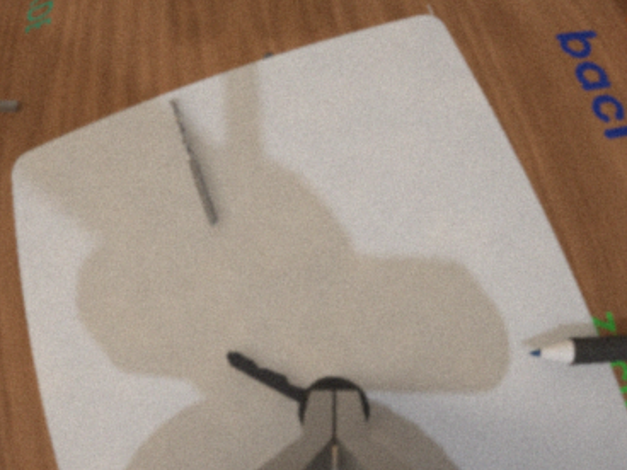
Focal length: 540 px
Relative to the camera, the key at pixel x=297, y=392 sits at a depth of 18.4 centimetres.
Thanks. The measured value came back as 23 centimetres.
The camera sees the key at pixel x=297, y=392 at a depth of 23 centimetres.
